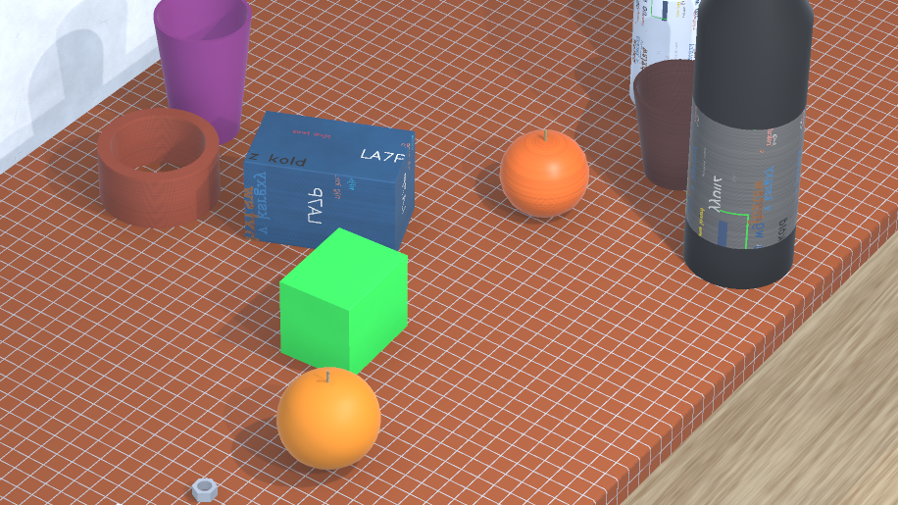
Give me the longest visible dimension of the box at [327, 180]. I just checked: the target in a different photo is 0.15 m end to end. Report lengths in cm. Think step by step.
Depth ≈ 286.6 cm
Edges: (244, 173), (413, 196)
Apparent size = √((413 - 244)² + (196 - 173)²) = 171 px
Focal length ≈ 3650 px
Physical size = depth × apparent size / focal length = 286.6 × 171 / 3650 = 13.4 cm
